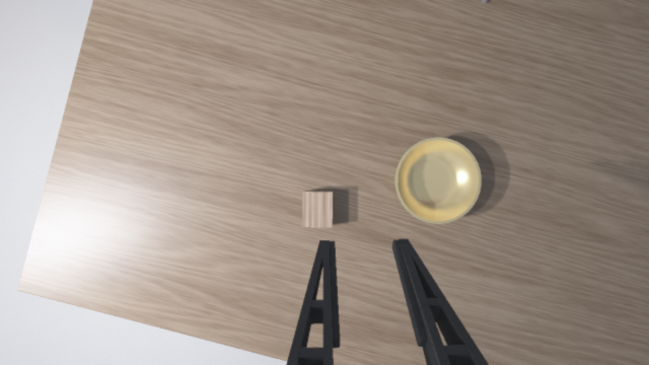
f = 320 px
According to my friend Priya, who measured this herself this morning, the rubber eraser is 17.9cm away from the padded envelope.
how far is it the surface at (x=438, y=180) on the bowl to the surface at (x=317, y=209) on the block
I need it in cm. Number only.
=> 14.6
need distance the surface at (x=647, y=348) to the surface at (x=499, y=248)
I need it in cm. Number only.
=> 21.4
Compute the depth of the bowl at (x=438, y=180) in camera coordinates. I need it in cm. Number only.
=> 37.3
